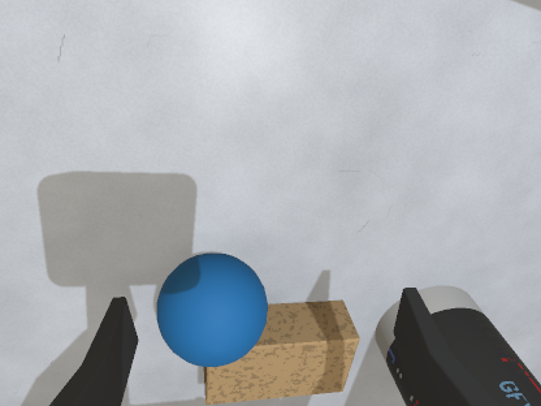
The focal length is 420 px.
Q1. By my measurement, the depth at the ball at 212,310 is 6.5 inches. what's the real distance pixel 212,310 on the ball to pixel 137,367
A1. 4.2 inches

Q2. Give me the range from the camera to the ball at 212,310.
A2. 6.5 inches

